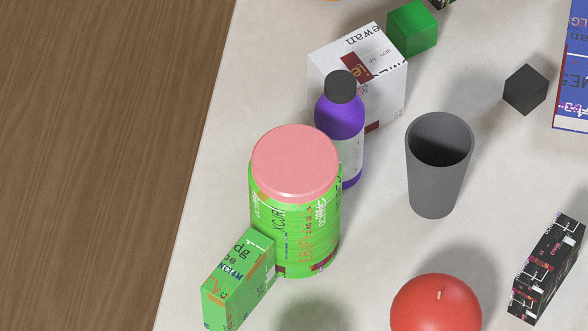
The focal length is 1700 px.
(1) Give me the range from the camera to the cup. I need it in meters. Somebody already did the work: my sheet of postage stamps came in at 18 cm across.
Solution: 1.64
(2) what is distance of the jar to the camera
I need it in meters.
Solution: 1.5
